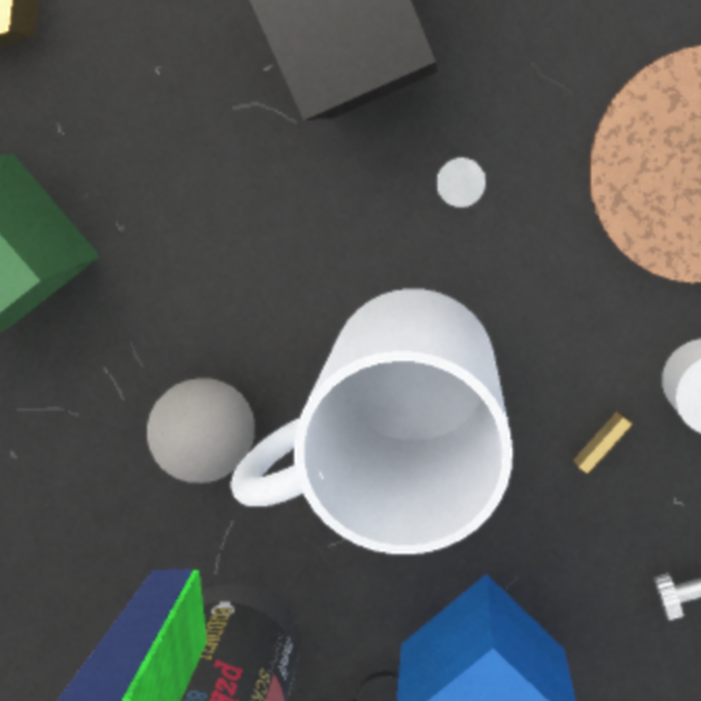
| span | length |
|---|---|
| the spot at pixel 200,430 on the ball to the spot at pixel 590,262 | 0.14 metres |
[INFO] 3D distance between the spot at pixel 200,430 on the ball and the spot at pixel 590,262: 0.14 metres
